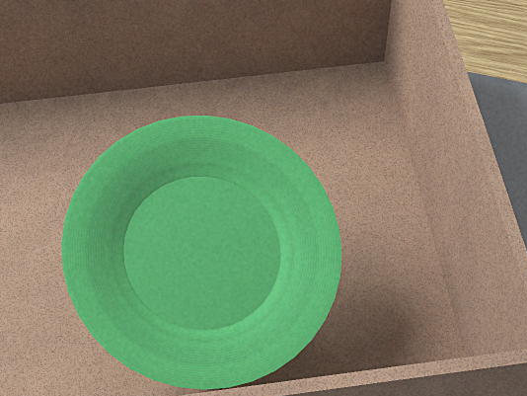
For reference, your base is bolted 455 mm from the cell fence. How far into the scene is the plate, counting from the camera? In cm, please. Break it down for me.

True span: about 19.1 cm
Edge pixels: (76, 189), (327, 315)
Apparent span = sqrt((327 - 76)^2 + (315 - 189)^2) = 281 px
Focal length: about 1020 px
Distance = focal length * true span / apparent span = 1020 * 19.1 / 281 = 69.3 cm
